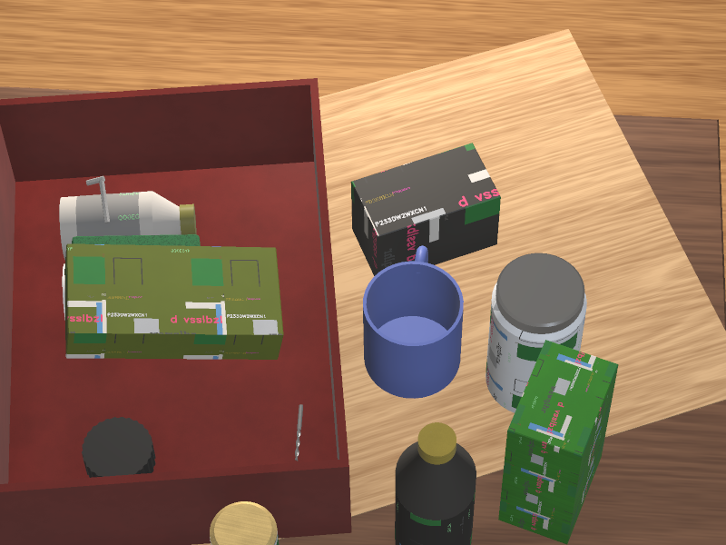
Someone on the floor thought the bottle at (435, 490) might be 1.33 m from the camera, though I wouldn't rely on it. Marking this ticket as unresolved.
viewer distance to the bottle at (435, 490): 1.57 m.
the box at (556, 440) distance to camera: 1.57 m.
